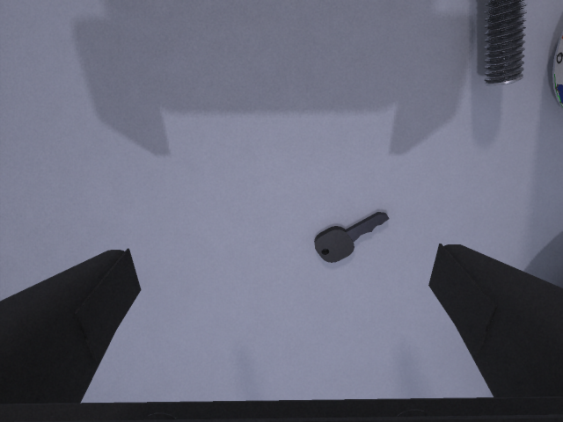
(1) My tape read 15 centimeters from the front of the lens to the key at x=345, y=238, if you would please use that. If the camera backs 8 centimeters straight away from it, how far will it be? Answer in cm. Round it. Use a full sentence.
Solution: That comes to 23 centimeters.
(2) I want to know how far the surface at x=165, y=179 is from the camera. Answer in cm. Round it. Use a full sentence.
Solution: The surface at x=165, y=179 is at a depth of 14 centimeters.
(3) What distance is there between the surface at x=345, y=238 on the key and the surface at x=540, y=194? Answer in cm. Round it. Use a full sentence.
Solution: The direct distance between the surface at x=345, y=238 on the key and the surface at x=540, y=194 works out to 9 centimeters.
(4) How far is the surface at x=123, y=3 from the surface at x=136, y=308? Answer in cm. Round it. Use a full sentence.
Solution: In the real scene, the surface at x=123, y=3 and the surface at x=136, y=308 are separated by 15 centimeters, point to point.
